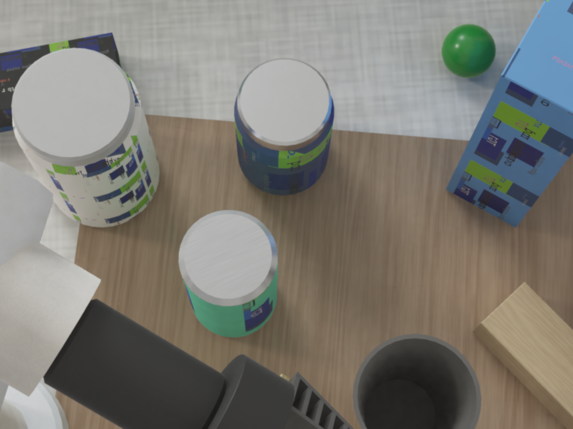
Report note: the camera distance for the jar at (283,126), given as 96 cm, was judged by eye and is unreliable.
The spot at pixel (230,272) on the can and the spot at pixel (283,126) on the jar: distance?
approx 11.3 cm
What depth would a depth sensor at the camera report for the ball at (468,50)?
I'd estimate 87.5 cm.
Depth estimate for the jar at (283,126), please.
Its depth is about 77.7 cm.
